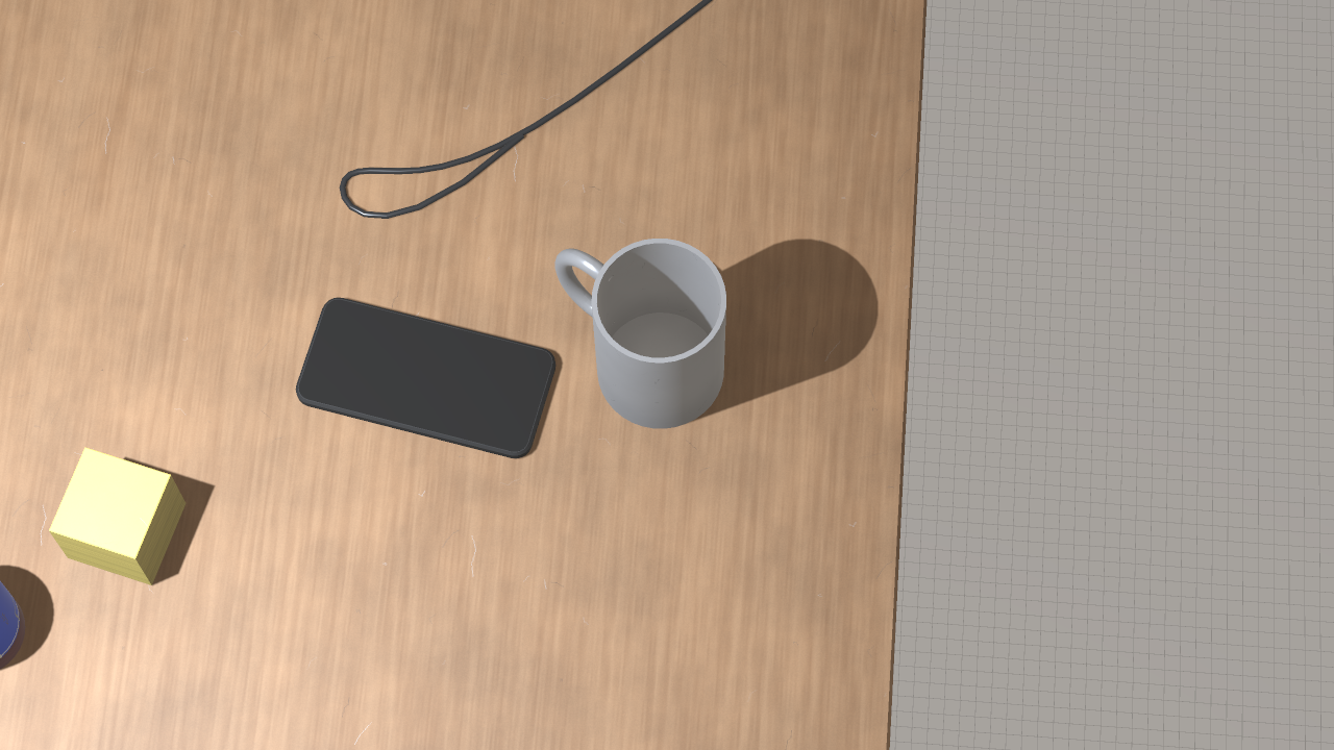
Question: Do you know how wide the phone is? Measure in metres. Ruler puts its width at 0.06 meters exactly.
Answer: 0.06 meters

